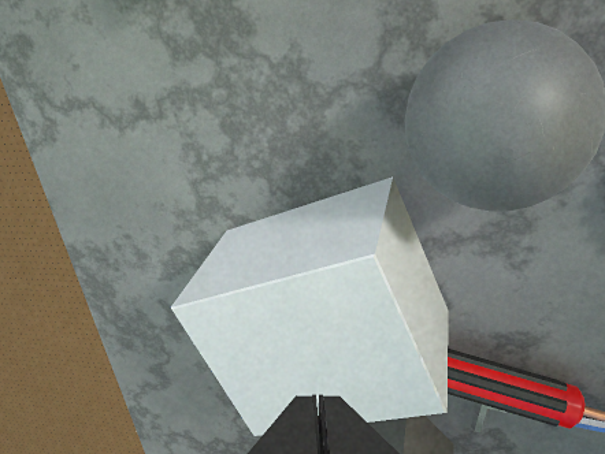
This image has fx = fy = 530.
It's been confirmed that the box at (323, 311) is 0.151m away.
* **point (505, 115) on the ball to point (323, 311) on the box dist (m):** 0.071
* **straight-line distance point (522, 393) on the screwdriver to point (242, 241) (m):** 0.115
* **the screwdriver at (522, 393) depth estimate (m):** 0.194
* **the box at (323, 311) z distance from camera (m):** 0.151
